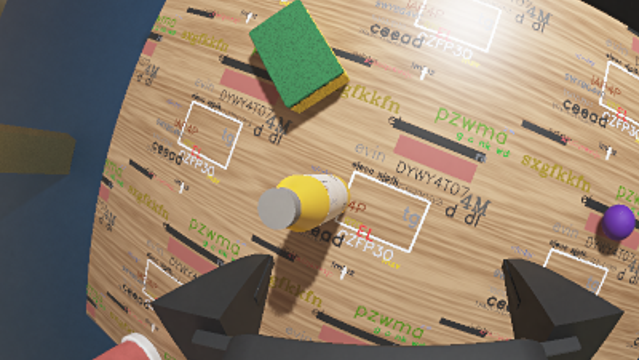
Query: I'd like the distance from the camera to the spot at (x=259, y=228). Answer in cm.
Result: 41.1
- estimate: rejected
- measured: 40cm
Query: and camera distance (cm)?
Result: 40
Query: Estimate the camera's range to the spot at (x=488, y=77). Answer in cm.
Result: 32
